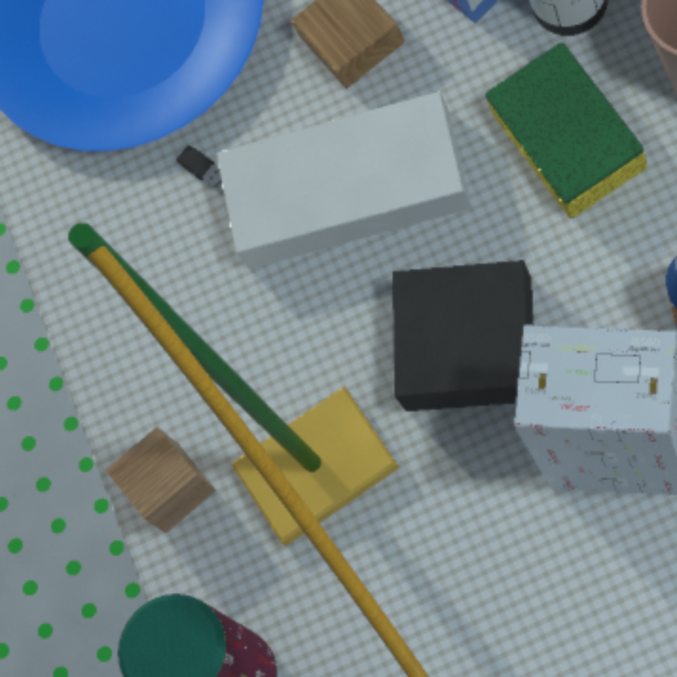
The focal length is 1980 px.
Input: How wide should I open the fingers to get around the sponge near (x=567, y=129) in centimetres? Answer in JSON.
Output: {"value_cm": 7}
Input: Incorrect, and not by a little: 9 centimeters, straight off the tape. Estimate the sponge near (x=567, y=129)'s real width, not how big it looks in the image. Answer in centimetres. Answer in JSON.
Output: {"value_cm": 9}
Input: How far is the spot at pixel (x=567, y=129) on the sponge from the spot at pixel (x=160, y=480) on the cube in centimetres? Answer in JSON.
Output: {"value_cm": 49}
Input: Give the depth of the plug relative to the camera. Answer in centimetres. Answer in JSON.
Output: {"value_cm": 191}
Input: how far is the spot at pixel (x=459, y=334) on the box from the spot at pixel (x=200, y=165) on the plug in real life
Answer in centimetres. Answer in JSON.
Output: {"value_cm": 33}
